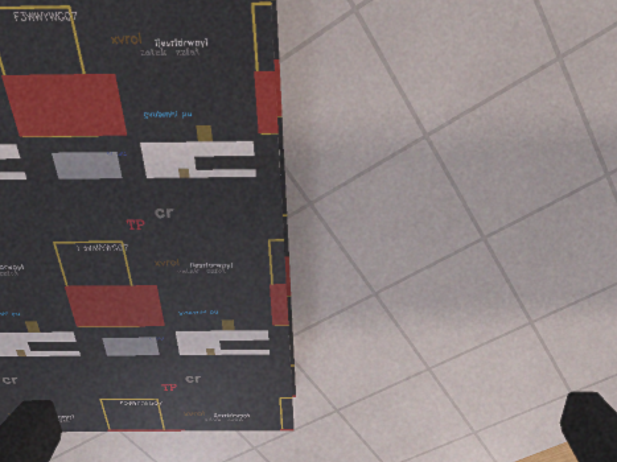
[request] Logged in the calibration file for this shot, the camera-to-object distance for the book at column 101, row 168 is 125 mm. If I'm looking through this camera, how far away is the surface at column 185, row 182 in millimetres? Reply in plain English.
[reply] It's 126 mm away.
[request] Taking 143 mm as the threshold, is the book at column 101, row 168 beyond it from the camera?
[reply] no
